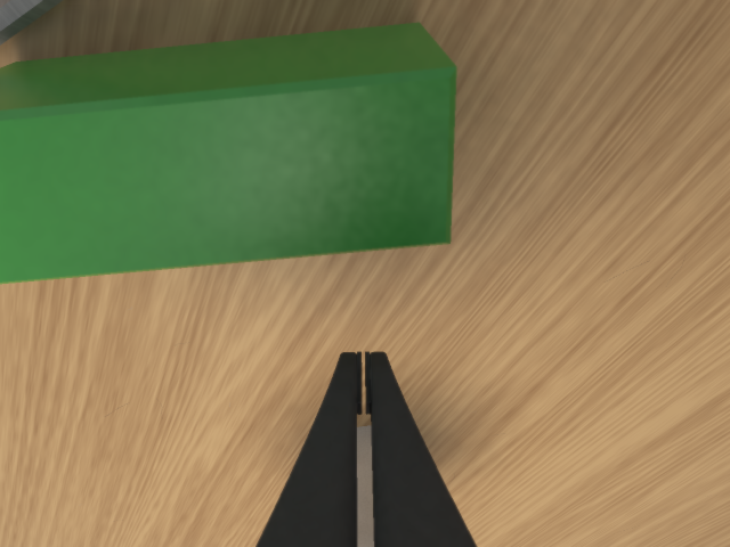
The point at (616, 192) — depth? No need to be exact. I'd estimate 16 cm.
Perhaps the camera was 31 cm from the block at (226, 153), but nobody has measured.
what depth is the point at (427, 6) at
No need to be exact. 12 cm, roughly.
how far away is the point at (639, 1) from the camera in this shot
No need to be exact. 12 cm, roughly.
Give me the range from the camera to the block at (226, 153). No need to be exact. 9 cm.
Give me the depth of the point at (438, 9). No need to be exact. Estimated at 12 cm.
